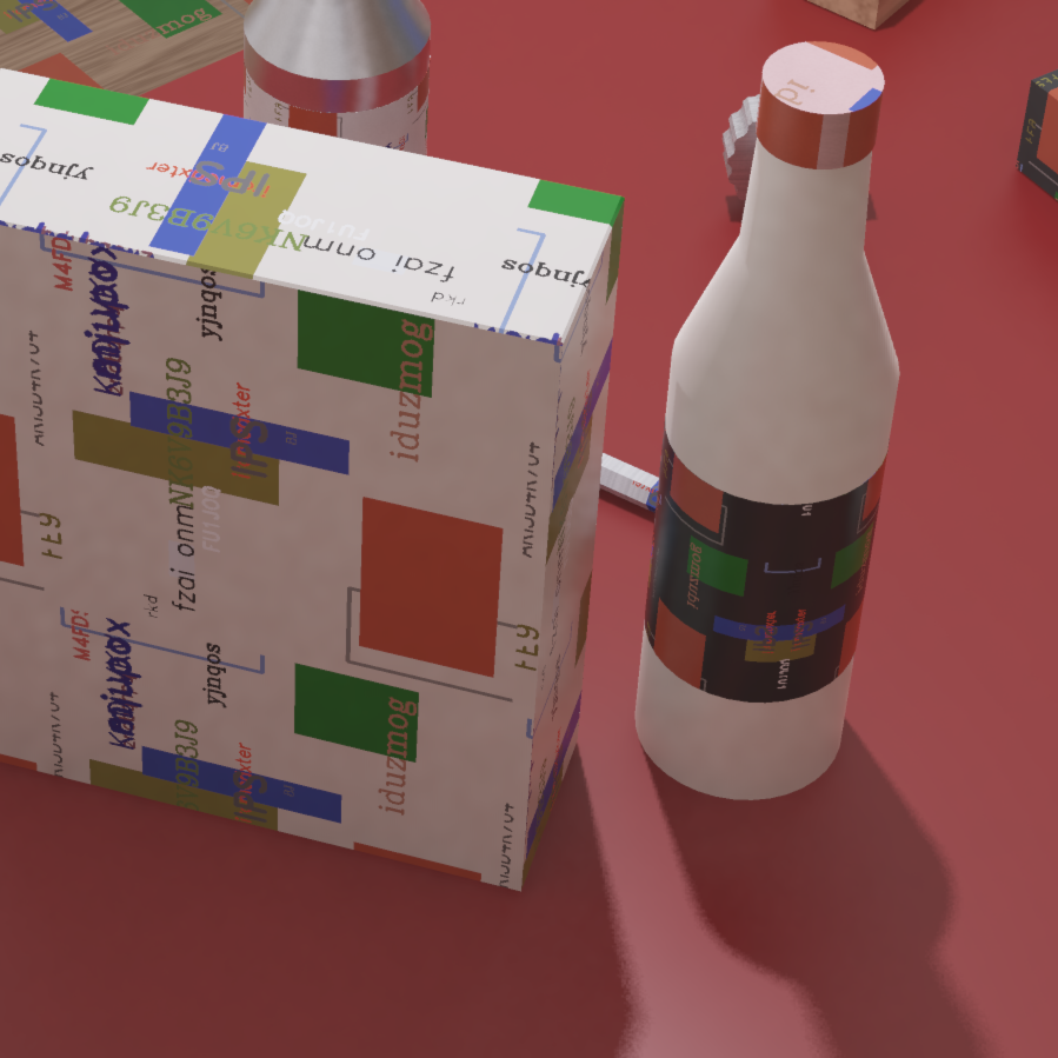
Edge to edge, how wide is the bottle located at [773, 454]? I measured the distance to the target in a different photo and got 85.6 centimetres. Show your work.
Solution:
Distance from the camera: about 94.7 cm
Endpoints: (667, 404), (888, 436)
Apparent span = sqrt((888 - 667)^2 + (436 - 404)^2) = 223 px
Focal length: about 3600 px
True span = distance from the camera * apparent span / focal length = 94.7 * 223 / 3600 = 5.9 cm
